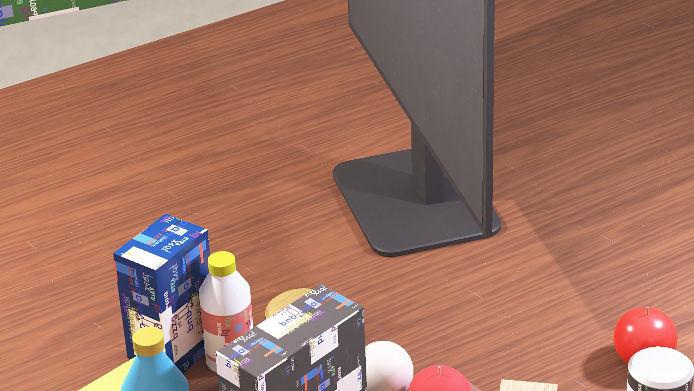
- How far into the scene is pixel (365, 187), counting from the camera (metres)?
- 2.25 metres or so.
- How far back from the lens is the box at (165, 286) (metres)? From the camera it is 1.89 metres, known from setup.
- Based on your figure, 1.89 metres.
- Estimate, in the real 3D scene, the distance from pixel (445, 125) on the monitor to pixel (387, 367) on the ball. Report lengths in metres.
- Straight line: 0.31 metres.
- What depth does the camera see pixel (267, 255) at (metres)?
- Depth: 2.16 metres.
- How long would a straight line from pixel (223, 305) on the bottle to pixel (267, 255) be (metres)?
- Straight line: 0.25 metres.
